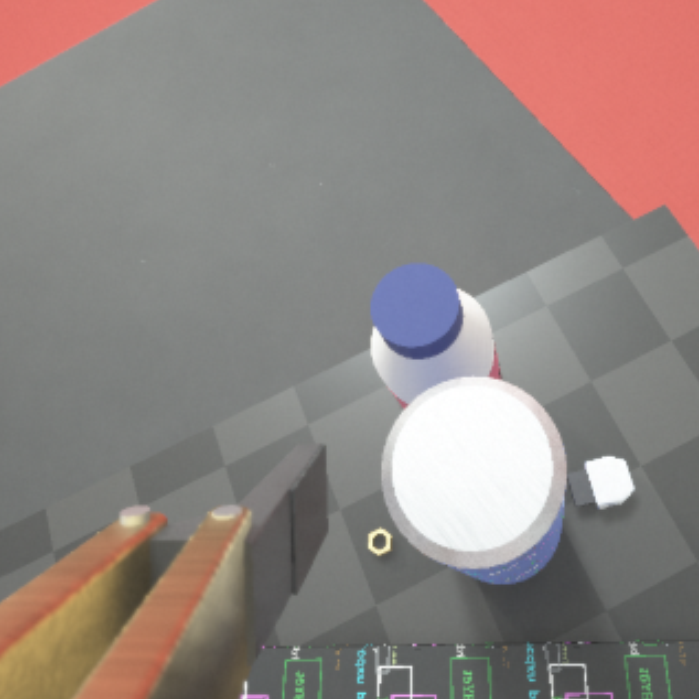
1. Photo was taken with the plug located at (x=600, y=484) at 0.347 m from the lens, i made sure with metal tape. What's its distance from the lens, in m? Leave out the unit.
0.347
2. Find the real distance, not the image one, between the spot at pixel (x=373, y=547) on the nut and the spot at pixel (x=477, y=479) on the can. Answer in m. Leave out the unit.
0.158
